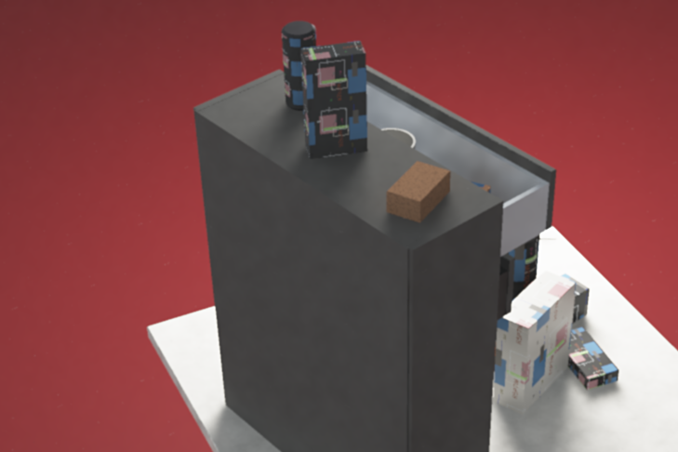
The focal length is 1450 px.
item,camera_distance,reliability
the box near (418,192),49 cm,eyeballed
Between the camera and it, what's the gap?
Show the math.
Real span ≈ 6.5 cm
Opposite edges: (402, 175), (434, 207)
Span in pixels = √((434 - 402)² + (207 - 175)²) = 45 px
Depth = focal length · real span / span in pixels = 1450 · 6.5 / 45 = 209.4 cm
